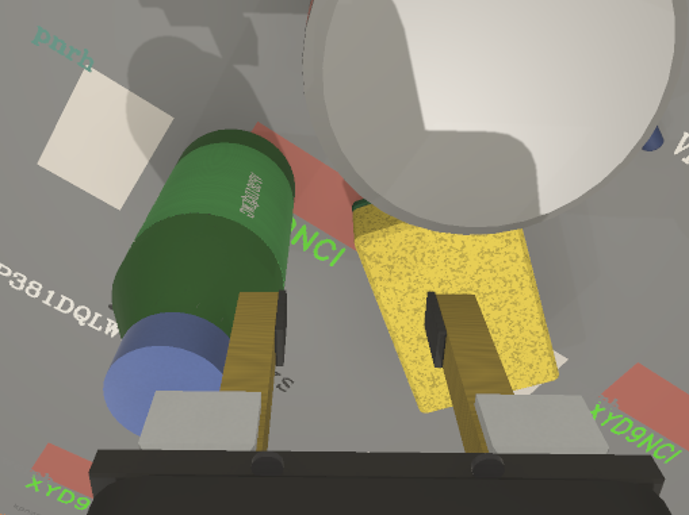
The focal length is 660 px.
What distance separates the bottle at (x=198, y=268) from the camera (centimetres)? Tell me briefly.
Approximately 16.6 centimeters.
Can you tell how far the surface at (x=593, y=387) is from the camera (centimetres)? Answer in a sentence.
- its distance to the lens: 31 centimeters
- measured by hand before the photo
It's 31 centimeters, as stated.
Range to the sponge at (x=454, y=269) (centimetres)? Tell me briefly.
Depth: 23.9 centimeters.
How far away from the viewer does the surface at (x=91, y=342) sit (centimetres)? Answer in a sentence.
It's 29.3 centimeters away.
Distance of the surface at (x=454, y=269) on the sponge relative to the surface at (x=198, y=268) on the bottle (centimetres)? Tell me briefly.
10.5 centimeters
